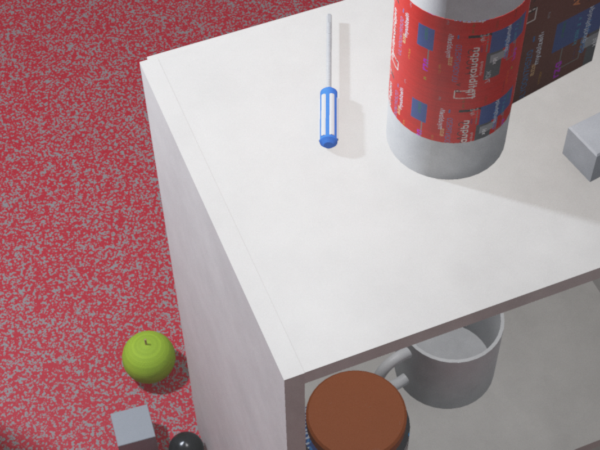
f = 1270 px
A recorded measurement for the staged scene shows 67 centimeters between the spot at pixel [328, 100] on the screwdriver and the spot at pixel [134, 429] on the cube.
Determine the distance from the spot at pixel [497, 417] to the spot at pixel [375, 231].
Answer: 35 centimeters
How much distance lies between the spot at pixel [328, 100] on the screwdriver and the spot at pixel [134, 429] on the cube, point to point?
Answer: From what you told me, 67 centimeters.
